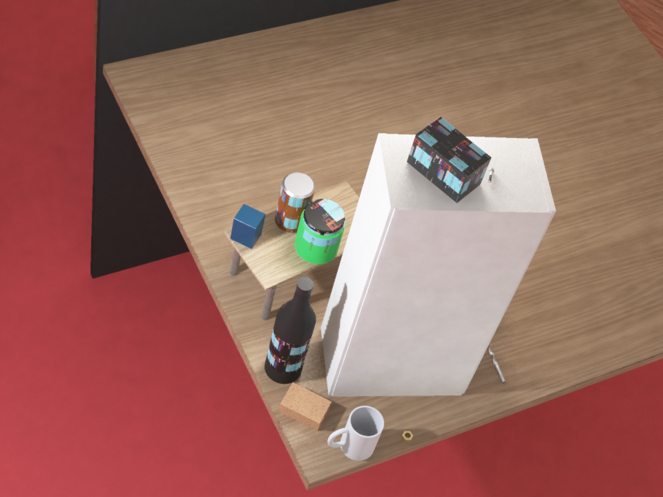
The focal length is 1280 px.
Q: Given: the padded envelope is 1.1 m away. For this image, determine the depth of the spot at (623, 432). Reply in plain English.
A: The camera is 3.7 m from the spot at (623, 432).
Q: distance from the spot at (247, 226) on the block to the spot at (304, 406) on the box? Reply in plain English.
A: It comes to 0.4 m.
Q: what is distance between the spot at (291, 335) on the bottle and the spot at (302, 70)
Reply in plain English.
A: The distance is about 0.9 m.
